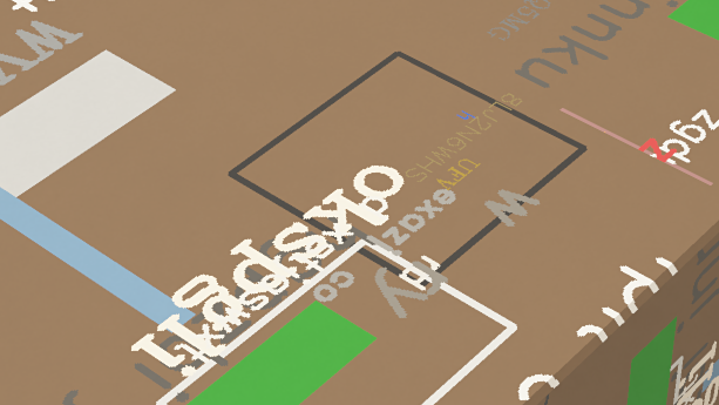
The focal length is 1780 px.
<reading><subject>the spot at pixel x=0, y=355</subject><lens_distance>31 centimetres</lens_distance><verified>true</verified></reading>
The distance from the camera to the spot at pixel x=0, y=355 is 31 centimetres.
